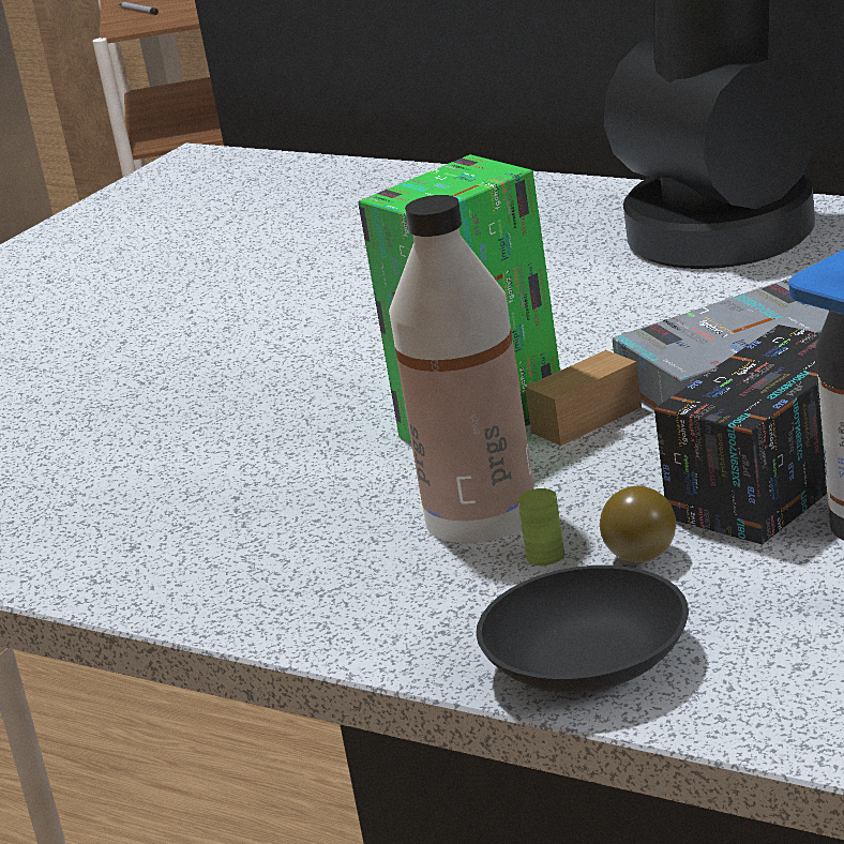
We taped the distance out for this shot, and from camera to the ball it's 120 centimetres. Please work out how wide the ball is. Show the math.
Distance from the camera ≈ 120.0 cm (given)
Edge pixels: (600, 524), (675, 524)
Size in the image = 675 - 600 = 75 px
Focal length ≈ 2210 px
Physical size = distance from the camera · size in the image / focal length = 120.0 · 75 / 2210 = 4.1 cm
